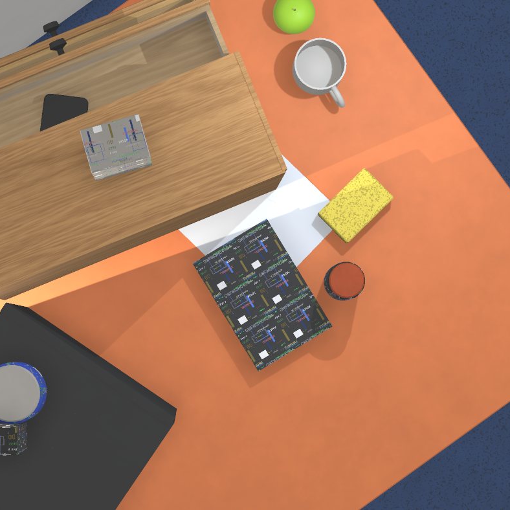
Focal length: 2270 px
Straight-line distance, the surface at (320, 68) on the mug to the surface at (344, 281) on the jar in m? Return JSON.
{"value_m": 0.38}
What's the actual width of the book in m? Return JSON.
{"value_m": 0.15}
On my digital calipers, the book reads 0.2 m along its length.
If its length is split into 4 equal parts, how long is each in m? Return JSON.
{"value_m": 0.05}
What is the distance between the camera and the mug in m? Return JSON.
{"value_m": 3.63}
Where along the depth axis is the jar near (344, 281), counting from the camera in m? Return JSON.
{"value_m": 3.51}
